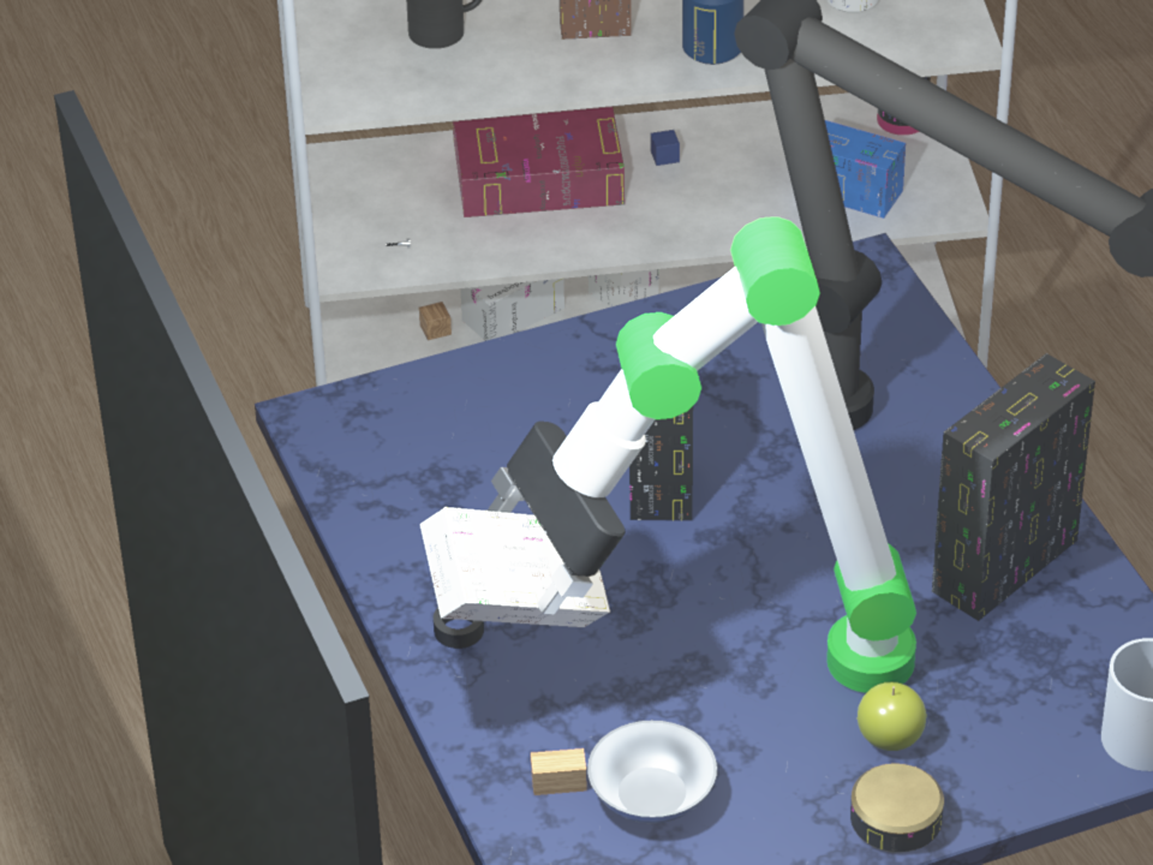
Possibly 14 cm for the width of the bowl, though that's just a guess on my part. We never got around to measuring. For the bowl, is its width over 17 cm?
Nope

